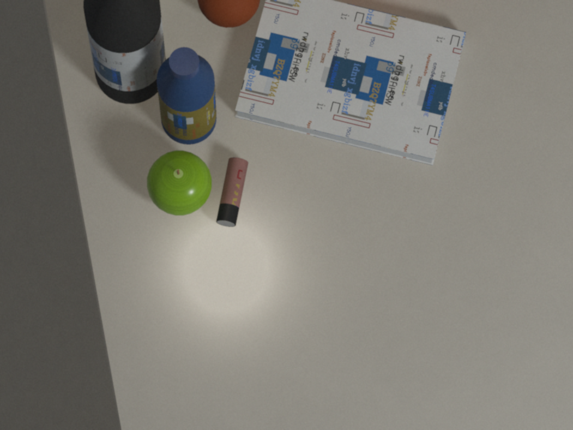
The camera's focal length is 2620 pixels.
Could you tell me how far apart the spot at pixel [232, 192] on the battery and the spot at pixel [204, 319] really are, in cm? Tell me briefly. Looks like 14 centimetres.
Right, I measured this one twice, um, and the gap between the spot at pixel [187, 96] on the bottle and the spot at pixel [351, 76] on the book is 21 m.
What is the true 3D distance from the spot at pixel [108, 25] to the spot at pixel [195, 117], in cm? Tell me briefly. Close to 16 centimetres.
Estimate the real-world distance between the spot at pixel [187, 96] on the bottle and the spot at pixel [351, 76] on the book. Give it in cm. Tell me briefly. That 21 m doesn't fit this picture. I'd estimate 21 centimetres.
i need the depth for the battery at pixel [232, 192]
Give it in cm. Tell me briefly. I'd estimate 271 centimetres.
